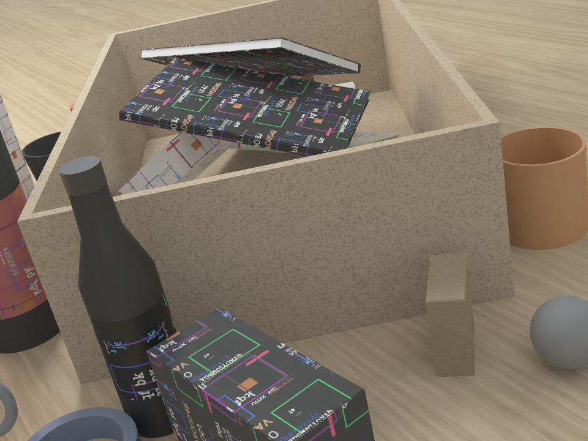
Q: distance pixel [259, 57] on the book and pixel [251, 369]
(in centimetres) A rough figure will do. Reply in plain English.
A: Around 47 cm.
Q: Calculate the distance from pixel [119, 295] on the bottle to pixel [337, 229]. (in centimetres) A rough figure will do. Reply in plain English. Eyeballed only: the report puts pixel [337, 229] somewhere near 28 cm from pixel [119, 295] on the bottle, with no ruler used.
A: Roughly 20 cm in a straight line.
